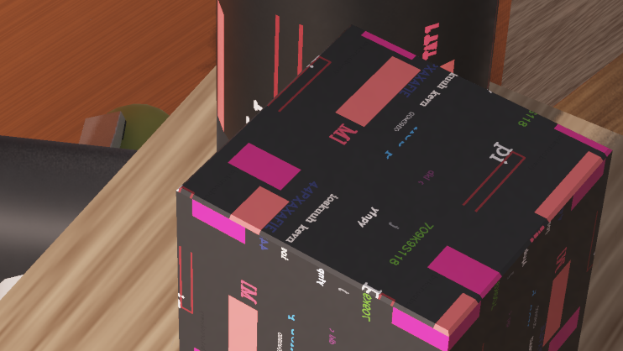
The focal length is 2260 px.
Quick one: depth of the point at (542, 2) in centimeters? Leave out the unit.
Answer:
291.1
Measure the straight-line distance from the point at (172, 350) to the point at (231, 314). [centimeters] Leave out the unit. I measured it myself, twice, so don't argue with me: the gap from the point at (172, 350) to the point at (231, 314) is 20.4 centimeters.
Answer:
20.4
